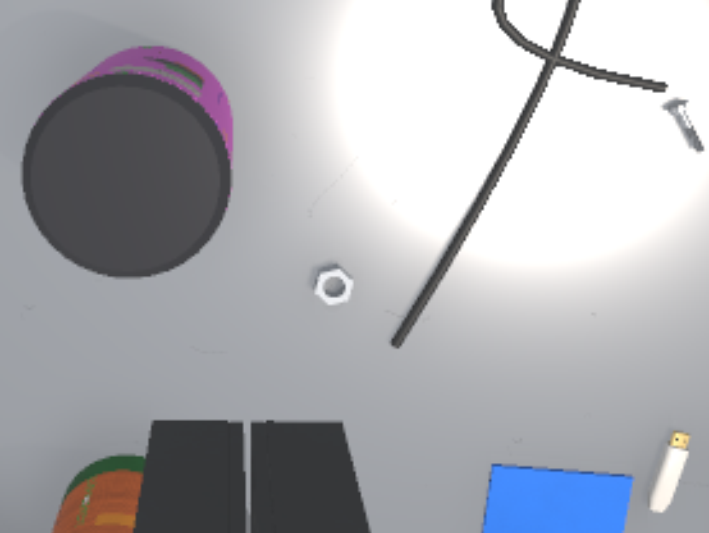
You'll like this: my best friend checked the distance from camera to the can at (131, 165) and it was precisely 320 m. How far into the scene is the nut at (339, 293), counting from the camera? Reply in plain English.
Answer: I'd estimate 456 mm.
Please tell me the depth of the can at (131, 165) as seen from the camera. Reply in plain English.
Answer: That 320 m doesn't fit this picture. I'd estimate 320 mm.
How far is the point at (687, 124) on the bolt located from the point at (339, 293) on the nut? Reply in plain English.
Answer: roughly 173 mm
